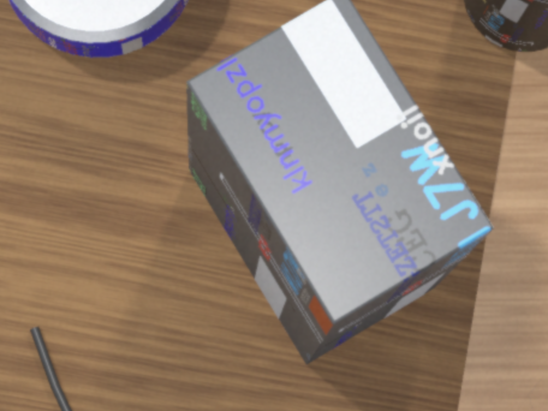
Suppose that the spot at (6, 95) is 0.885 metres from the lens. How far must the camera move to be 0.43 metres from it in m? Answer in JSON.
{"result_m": 0.455}
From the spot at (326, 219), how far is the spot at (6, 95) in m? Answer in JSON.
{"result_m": 0.24}
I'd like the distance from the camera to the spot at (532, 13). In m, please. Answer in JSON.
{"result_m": 0.829}
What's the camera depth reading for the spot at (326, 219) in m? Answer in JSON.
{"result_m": 0.698}
